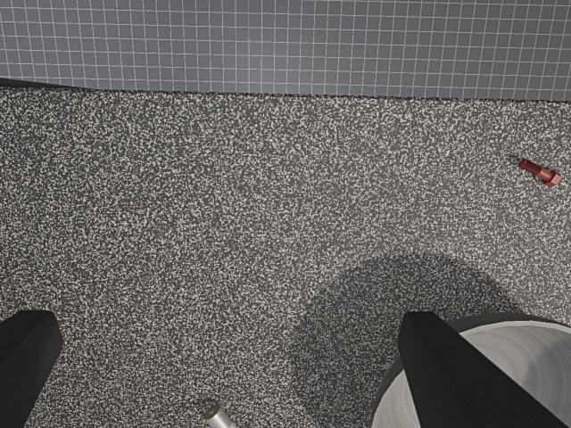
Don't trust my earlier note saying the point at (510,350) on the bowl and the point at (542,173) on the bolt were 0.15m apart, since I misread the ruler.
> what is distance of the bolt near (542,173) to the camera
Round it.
0.24m
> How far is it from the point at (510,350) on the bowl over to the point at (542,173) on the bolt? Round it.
0.13m
